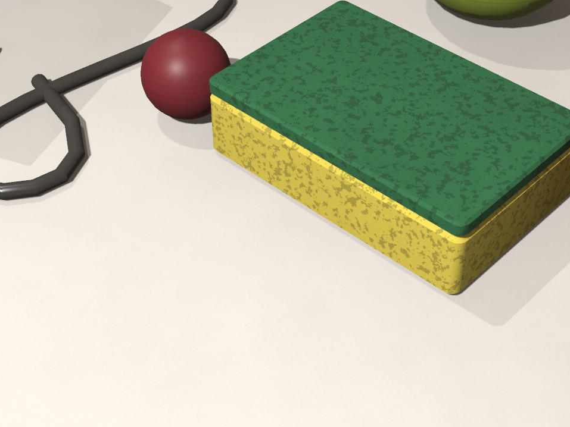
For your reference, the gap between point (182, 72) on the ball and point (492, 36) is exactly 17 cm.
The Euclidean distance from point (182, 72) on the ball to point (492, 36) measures 17 cm.
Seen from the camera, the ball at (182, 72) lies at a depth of 48.7 cm.
